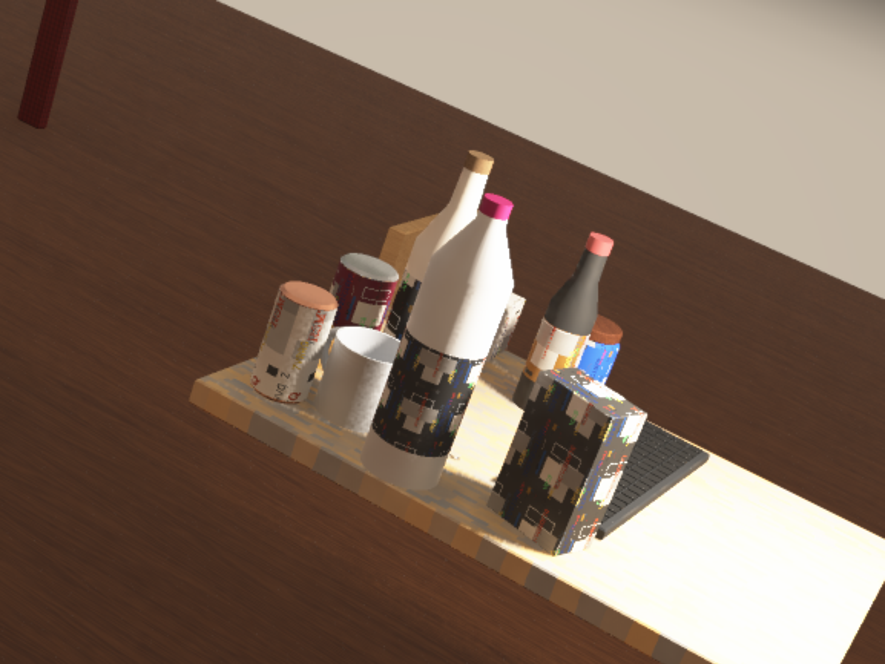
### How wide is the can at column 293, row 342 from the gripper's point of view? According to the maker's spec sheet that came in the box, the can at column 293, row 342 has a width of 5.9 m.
Roughly 0.06 m. The 5.9 m figure must have the wrong number or unit.

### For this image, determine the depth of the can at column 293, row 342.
1.7 m.

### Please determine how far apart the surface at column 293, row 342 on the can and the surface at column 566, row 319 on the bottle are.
0.37 m.

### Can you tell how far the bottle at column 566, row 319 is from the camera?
1.9 m.

